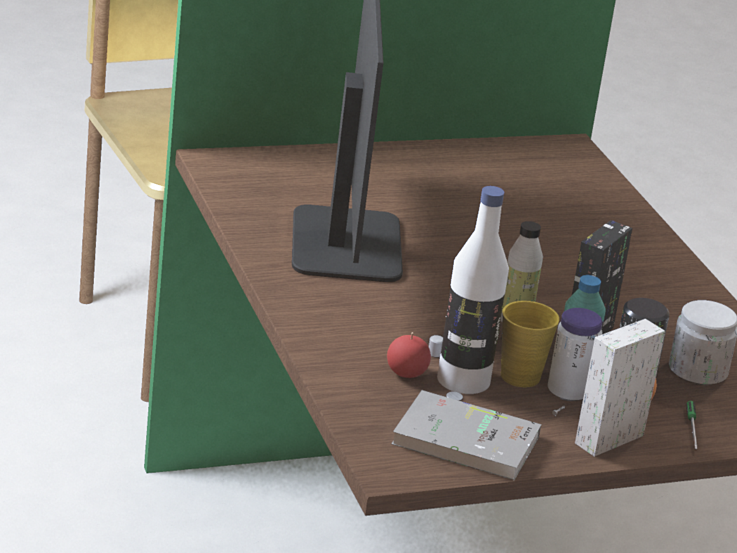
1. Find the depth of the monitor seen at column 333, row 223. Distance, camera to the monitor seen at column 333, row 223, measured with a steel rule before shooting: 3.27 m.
3.27 m
